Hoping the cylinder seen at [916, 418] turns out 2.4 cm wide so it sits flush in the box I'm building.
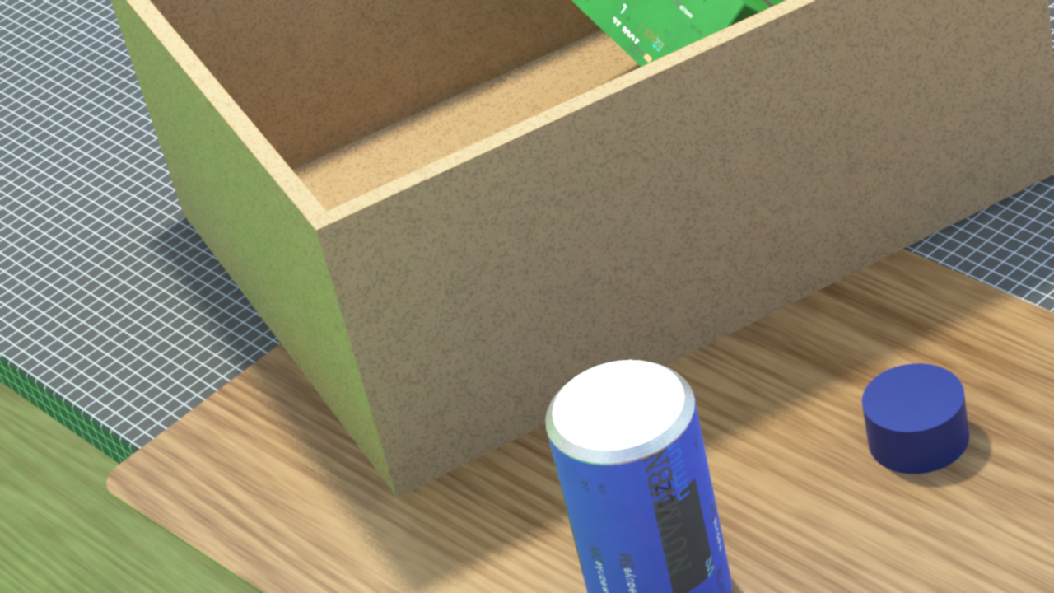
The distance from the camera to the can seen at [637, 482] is 117.3 cm.
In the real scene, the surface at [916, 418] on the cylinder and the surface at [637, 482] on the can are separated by 17.7 cm, point to point.
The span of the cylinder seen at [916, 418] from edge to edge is 4.7 cm.
